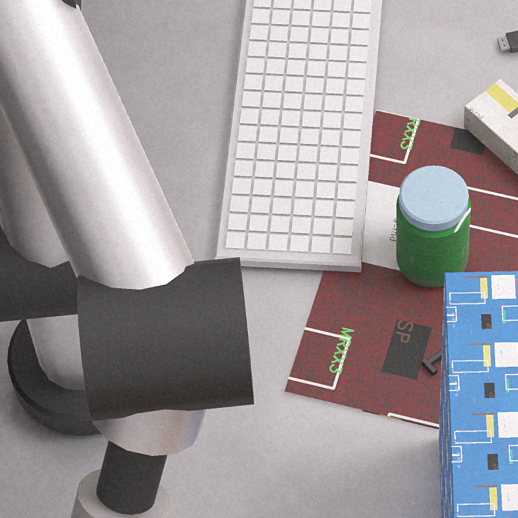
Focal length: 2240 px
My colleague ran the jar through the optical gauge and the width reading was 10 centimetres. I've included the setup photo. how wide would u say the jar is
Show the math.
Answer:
Actual size = 10.0 cm (given)
Answer: 10.0 cm
